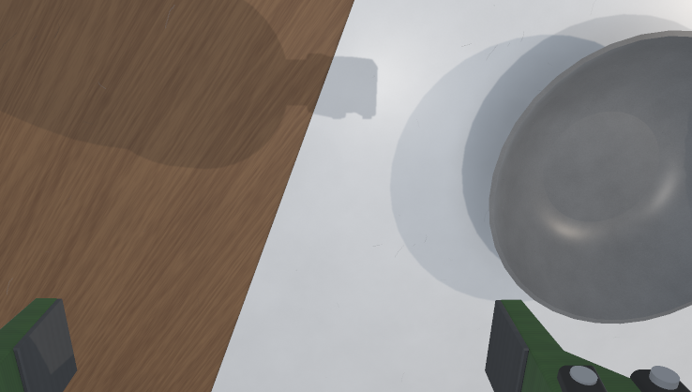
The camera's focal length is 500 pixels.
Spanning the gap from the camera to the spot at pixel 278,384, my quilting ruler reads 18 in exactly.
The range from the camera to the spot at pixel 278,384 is 18 in.
